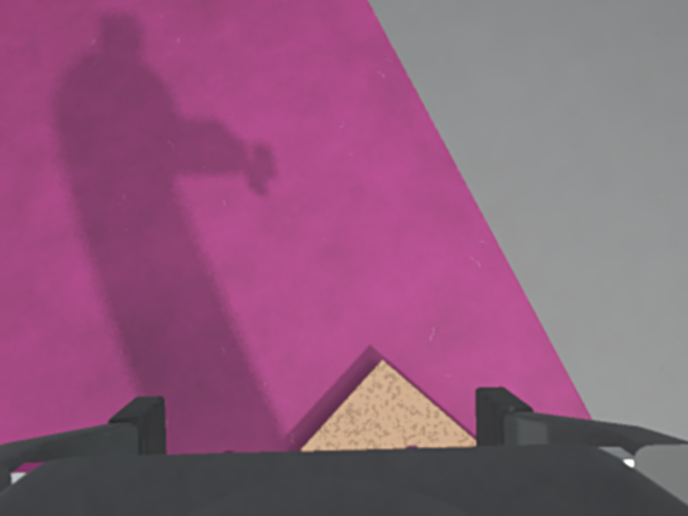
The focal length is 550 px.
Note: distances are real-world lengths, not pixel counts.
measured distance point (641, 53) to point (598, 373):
90.2 centimetres
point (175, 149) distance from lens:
53.8 centimetres
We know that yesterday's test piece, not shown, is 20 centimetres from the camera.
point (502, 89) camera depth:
151 centimetres
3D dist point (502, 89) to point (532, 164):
24.7 centimetres
